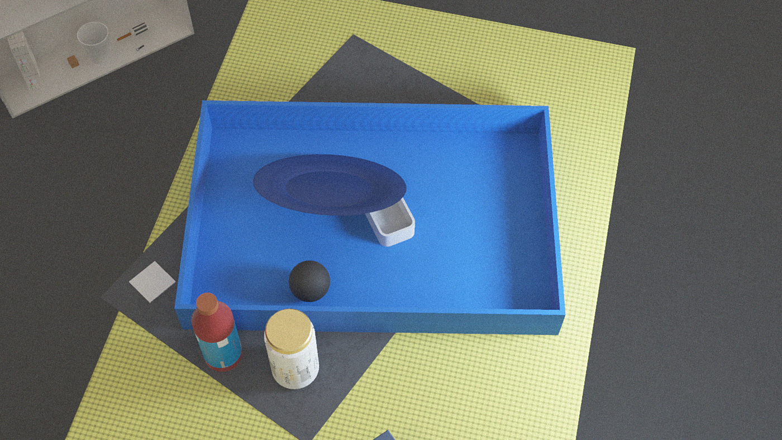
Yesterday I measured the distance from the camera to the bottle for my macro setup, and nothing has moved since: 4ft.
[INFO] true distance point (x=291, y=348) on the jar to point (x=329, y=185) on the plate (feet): 1
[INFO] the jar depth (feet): 4
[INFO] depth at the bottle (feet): 4
